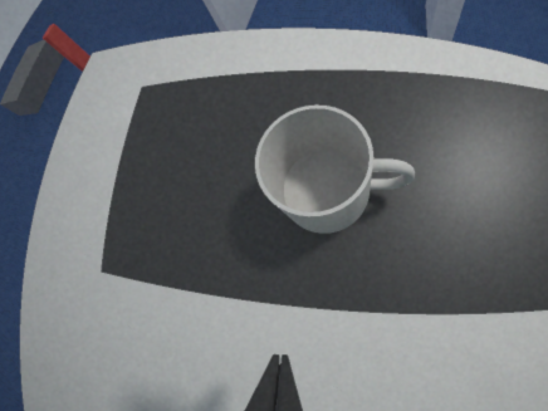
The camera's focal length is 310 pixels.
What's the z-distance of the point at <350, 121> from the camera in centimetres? 22.8 centimetres
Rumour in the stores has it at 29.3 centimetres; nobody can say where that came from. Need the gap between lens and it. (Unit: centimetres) 22.8 centimetres
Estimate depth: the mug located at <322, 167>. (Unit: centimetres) 30.9 centimetres
